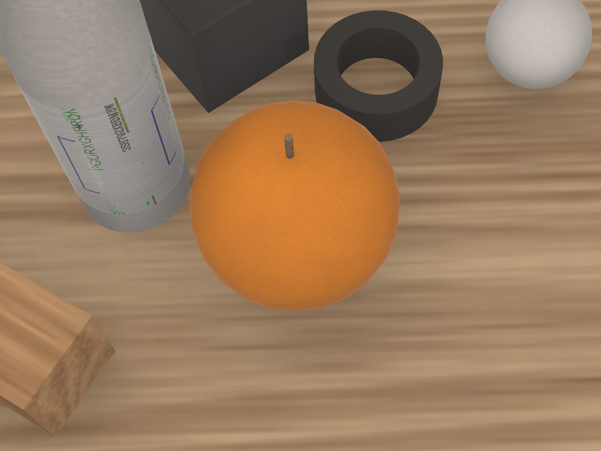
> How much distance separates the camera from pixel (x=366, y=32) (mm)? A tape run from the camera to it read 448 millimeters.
It's 448 millimeters.
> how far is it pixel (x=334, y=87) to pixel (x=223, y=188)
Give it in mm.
Straight line: 108 millimeters.
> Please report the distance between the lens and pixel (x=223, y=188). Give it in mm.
Depth: 348 millimeters.
